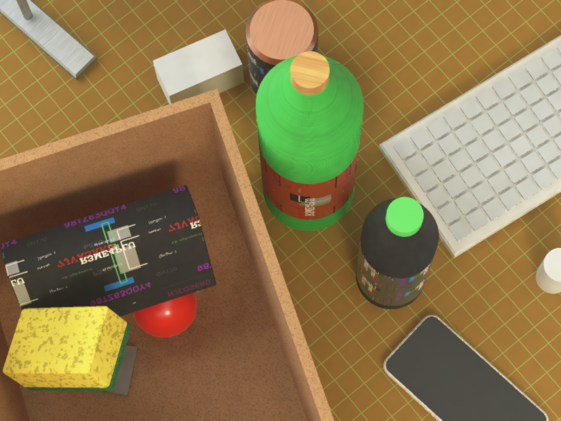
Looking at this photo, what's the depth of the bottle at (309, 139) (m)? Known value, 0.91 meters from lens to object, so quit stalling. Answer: 0.91 meters.
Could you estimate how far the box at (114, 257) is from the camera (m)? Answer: Roughly 0.97 meters.
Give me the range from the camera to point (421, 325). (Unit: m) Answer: Roughly 1.06 meters.
